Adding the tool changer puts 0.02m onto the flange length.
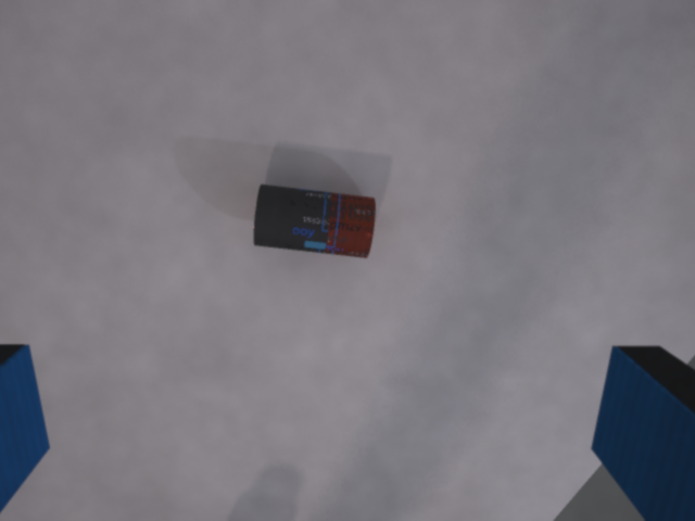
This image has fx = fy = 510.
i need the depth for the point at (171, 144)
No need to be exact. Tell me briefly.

0.27m or so.

